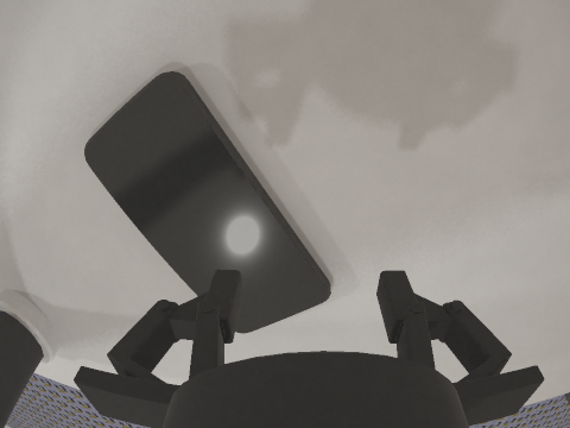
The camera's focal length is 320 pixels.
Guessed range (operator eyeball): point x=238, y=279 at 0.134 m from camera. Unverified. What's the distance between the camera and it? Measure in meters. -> 0.112 m
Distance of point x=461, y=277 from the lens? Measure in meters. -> 0.19 m
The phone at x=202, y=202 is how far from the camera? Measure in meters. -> 0.165 m
